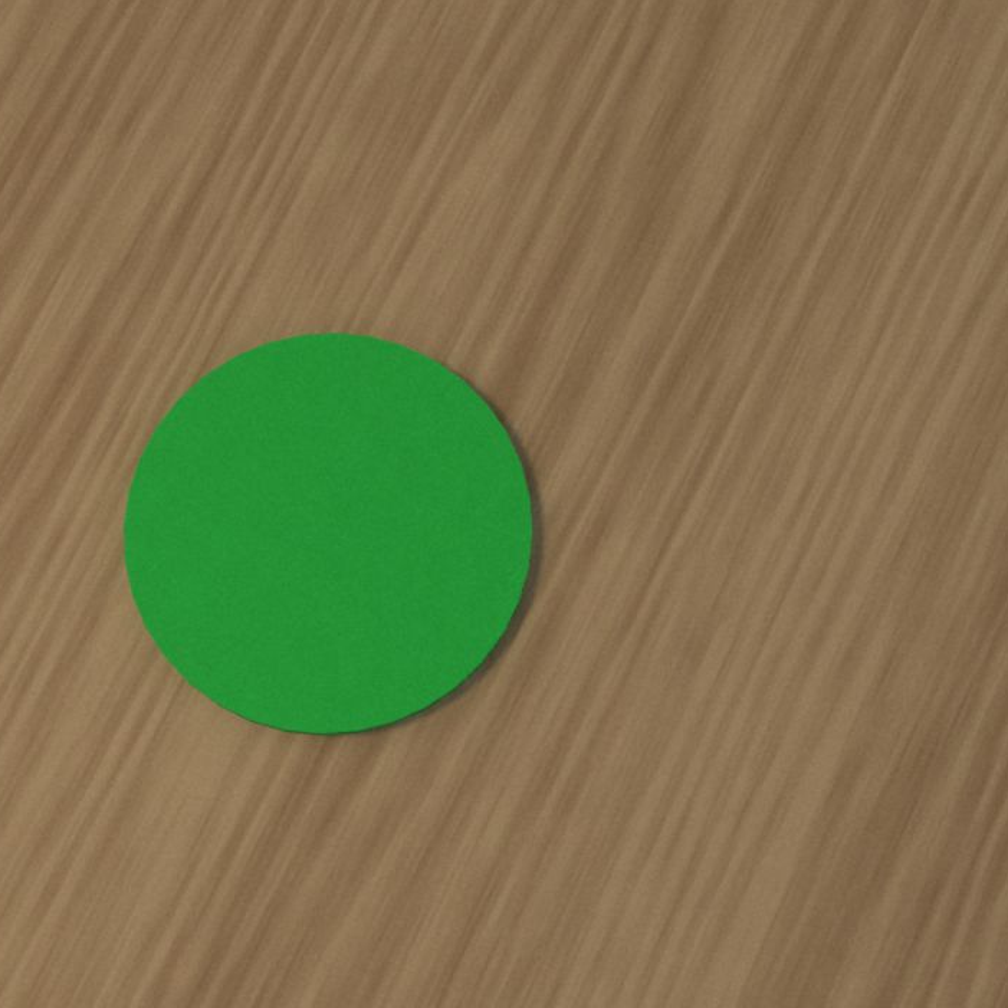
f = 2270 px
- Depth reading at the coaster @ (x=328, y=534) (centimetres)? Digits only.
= 48.5
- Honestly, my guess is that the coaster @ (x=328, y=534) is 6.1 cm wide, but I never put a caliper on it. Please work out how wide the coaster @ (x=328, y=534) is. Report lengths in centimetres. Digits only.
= 8.7
